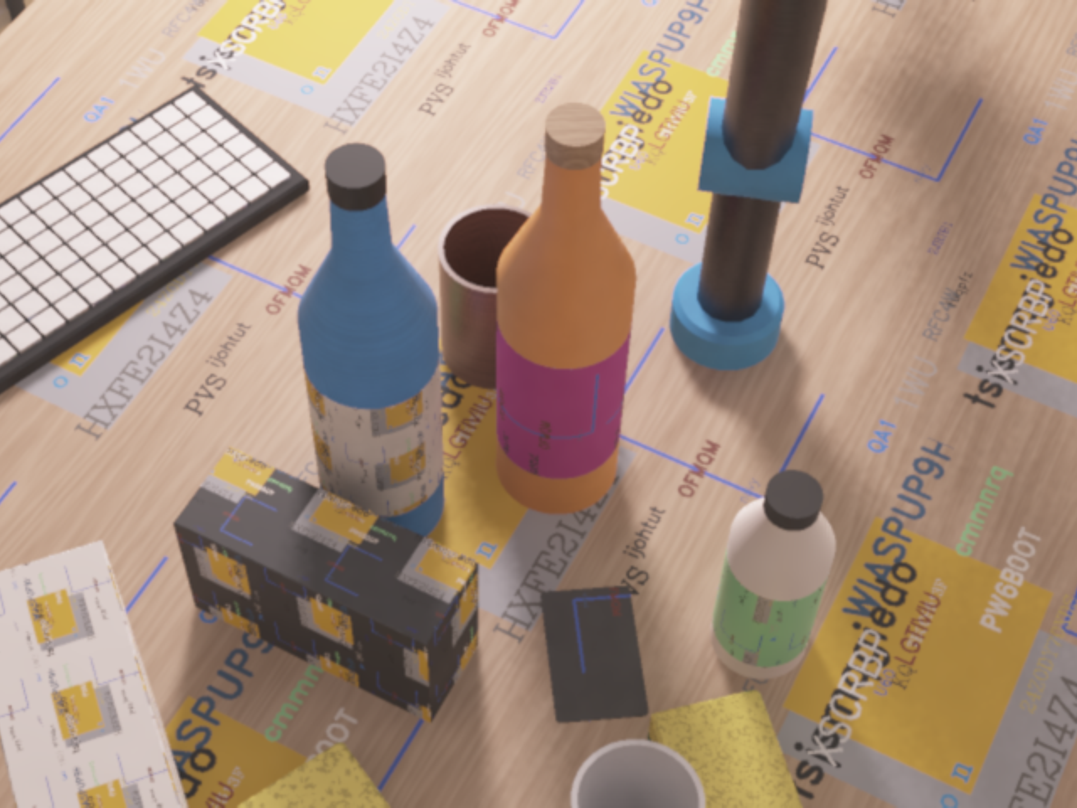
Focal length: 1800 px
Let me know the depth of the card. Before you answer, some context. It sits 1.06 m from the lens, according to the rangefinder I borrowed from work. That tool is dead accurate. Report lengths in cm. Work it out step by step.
Depth = 106.0 cm, as given
There's nothing to calculate: the depth is 106.0 cm.
